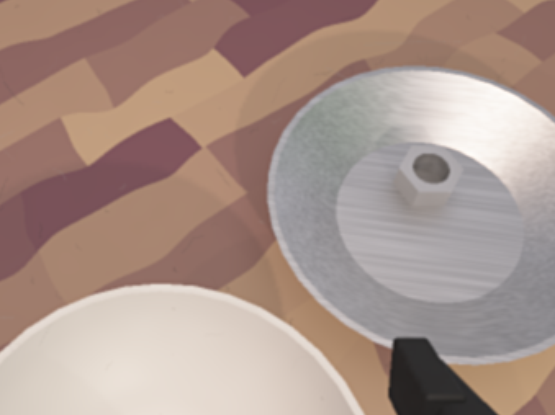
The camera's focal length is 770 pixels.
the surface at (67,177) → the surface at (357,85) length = 14.9 cm
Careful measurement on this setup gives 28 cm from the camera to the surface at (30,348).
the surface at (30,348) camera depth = 28 cm
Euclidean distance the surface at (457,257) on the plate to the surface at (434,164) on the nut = 4.7 cm
